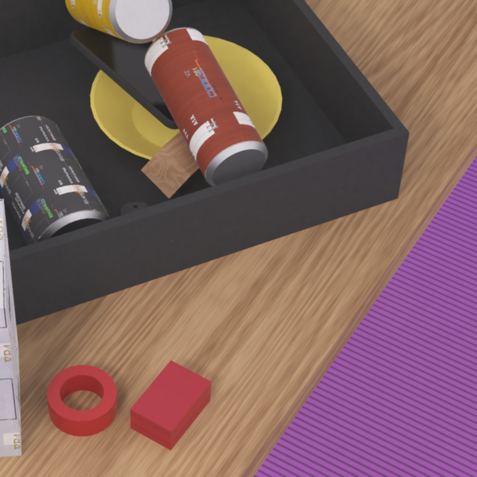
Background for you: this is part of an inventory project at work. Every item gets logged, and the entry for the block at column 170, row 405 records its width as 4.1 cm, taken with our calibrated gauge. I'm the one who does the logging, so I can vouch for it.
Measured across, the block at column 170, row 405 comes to 4.1 cm.
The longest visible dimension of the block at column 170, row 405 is 5.9 cm.
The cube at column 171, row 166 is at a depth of 124 cm.
